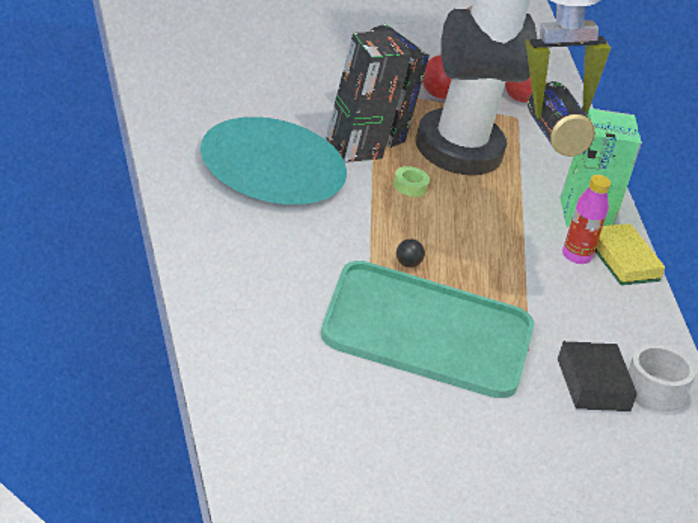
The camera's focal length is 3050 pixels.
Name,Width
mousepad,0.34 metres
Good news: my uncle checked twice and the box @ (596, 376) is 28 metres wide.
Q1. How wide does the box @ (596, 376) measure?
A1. It looks closer to 0.1 metres, so I'd double-check that 28 metres.

